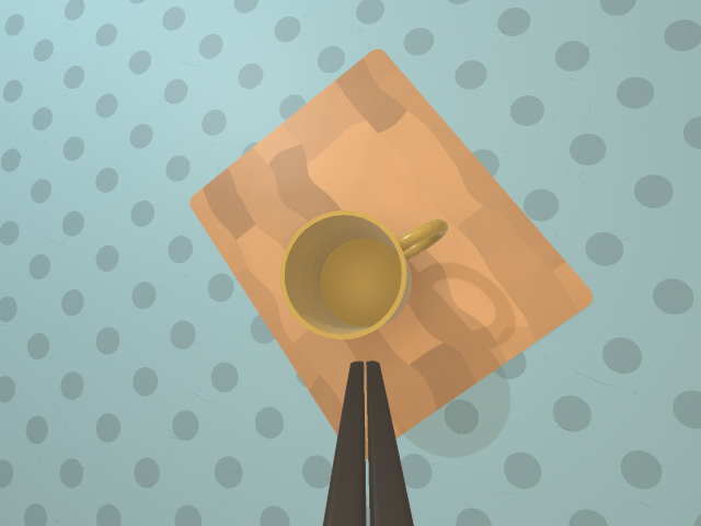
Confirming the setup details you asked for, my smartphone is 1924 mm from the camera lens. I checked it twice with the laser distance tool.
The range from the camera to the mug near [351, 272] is 327 mm.
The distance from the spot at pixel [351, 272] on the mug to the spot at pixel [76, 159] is 318 mm.
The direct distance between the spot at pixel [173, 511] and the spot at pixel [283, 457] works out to 114 mm.
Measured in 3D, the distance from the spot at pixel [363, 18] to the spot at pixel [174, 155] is 222 mm.
